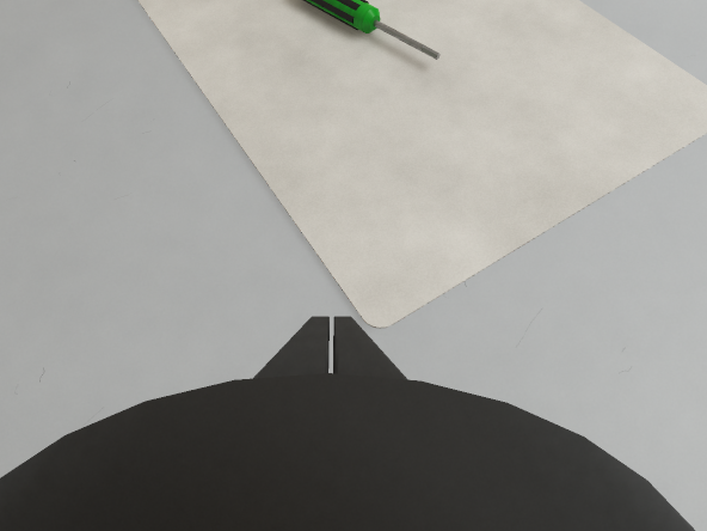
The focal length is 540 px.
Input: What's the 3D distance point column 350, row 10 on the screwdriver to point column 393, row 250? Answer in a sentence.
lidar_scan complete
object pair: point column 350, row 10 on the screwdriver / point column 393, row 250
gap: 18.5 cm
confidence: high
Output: Between point column 350, row 10 on the screwdriver and point column 393, row 250, the distance is 18.5 cm.
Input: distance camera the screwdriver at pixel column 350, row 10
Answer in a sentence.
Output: In camera coordinates, the screwdriver at pixel column 350, row 10 has a depth of 36.8 cm.
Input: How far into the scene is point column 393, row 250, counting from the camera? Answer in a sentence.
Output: The range from the camera to point column 393, row 250 is 28.5 cm.
